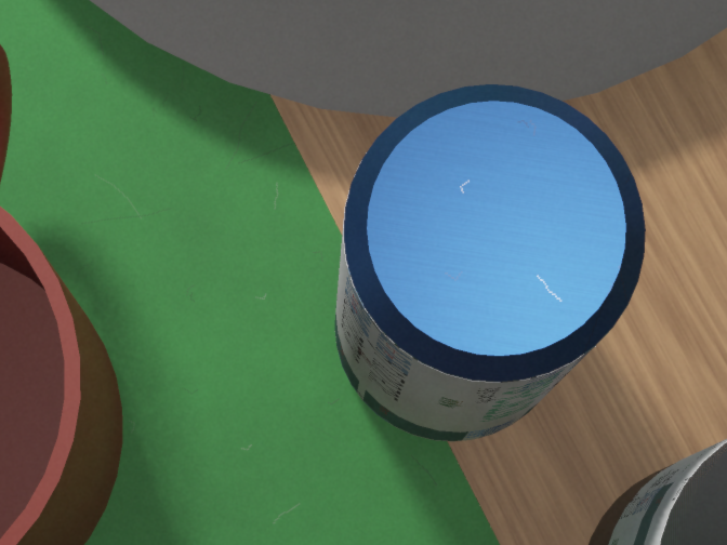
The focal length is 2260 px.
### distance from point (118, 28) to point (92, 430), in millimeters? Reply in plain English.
About 123 millimetres apart.

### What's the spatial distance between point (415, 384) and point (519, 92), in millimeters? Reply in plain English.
61 millimetres or so.

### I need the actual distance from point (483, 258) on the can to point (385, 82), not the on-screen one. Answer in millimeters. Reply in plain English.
Just about 132 millimetres.

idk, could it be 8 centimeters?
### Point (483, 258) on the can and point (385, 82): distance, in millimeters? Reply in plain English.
Approximately 132 millimetres.

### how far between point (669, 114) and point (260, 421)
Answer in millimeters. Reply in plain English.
Around 120 millimetres, point to point.

